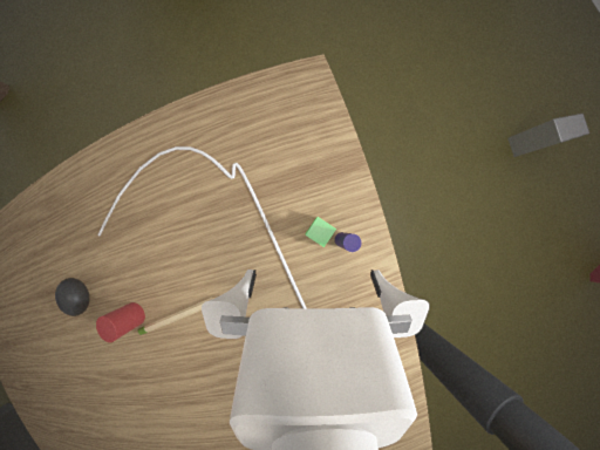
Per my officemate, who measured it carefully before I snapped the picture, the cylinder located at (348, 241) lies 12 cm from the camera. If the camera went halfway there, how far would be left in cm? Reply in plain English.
That comes to 6cm.
